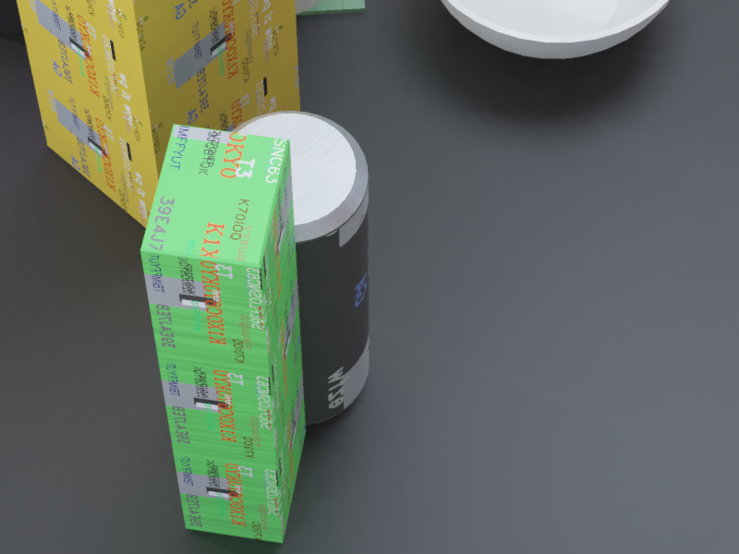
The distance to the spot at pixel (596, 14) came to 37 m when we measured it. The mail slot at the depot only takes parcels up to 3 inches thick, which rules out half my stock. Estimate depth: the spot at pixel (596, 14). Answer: Roughly 37.3 inches. The 37 m figure must have the wrong number or unit.
